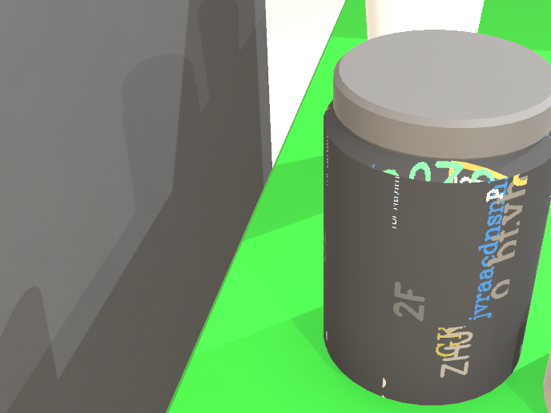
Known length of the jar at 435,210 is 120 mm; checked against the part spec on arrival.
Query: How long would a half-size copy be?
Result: 60 mm
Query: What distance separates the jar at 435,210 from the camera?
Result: 219 mm
